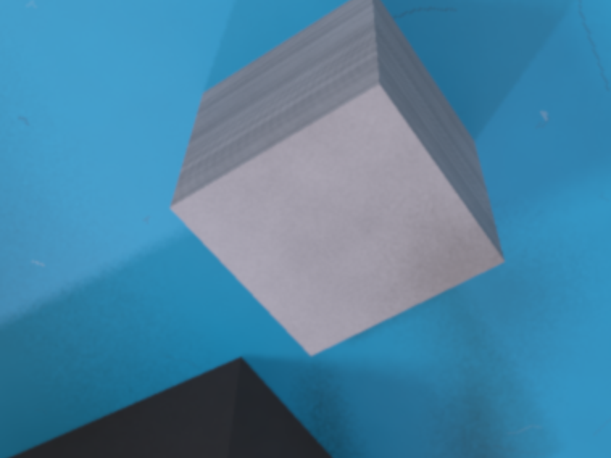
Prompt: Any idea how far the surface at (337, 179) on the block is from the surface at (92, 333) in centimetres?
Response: The surface at (337, 179) on the block and the surface at (92, 333) are 14.1cm apart.

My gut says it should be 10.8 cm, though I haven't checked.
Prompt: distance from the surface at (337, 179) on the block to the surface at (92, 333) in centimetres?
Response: The Euclidean distance from the surface at (337, 179) on the block to the surface at (92, 333) measures 14.1cm.

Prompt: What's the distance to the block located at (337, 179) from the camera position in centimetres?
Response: Measured from the camera, the block located at (337, 179) is 18.8cm away.

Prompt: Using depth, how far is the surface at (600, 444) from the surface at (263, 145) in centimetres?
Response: The 3D distance between the surface at (600, 444) and the surface at (263, 145) comes to 20.8cm.

